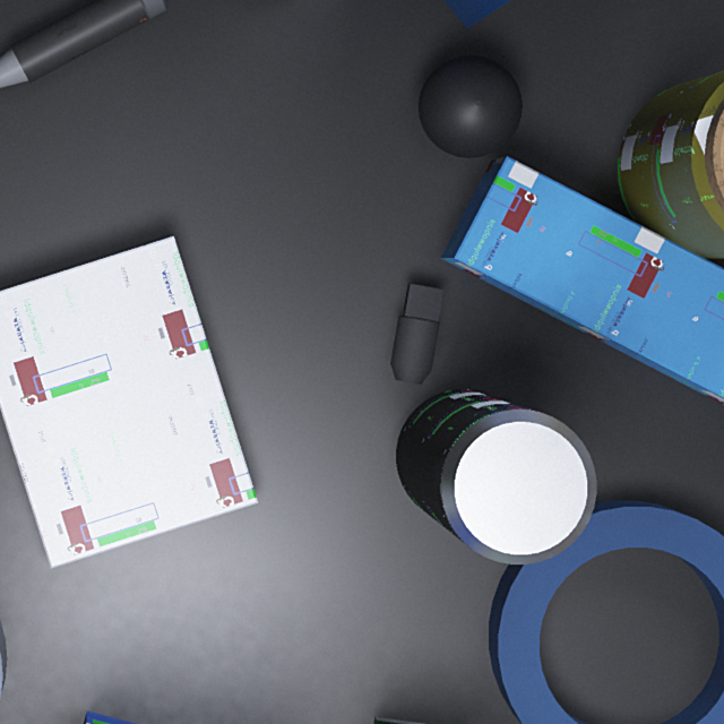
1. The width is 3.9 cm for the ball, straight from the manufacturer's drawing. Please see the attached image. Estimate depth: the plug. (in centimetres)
90.8 cm.
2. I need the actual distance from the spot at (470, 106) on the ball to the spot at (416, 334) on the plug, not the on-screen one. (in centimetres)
9.2 cm.
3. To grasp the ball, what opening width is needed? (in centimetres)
3.9 cm.
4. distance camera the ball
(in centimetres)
88.3 cm.
